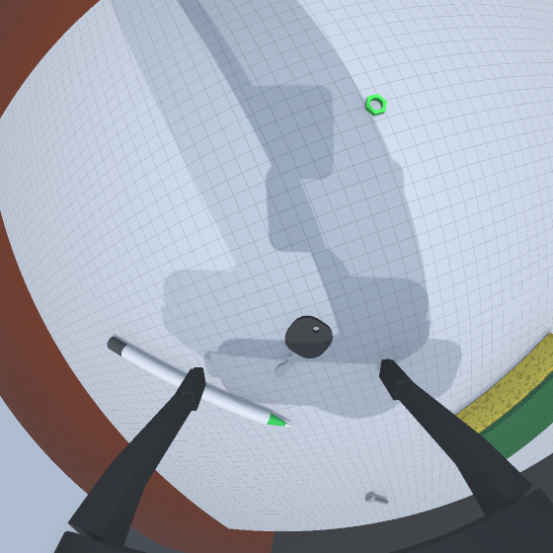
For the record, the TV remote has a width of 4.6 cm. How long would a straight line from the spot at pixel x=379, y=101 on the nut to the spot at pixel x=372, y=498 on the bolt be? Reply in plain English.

approx 32.7 cm

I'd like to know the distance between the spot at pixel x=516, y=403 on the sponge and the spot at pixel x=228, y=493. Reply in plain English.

30.1 cm

